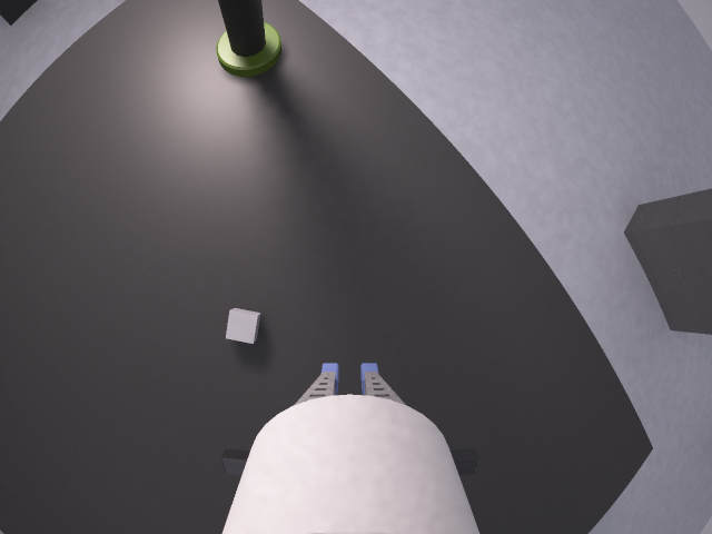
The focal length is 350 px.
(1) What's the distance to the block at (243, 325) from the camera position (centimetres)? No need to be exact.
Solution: It's 37 cm away.
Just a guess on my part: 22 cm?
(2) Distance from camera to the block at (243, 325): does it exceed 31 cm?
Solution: yes
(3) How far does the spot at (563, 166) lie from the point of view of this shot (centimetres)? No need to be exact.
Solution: Roughly 129 cm from the viewpoint.
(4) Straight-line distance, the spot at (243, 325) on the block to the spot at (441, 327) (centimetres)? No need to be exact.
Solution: It's about 24 cm.
